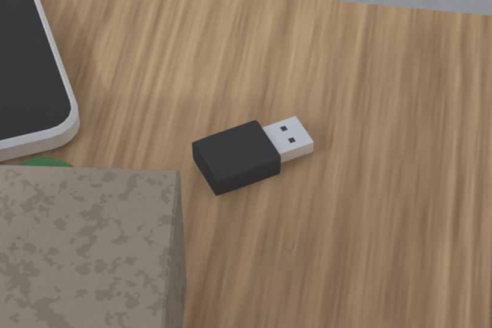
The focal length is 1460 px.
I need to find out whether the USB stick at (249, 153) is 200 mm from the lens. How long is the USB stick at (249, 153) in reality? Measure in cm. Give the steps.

Depth ≈ 43.1 cm
Edges: (200, 170), (307, 132)
Apparent size = √((307 − 200)² + (170 − 132)²) = 114 px
True size = depth × apparent size / focal length = 43.1 × 114 / 1460 = 3.4 cm
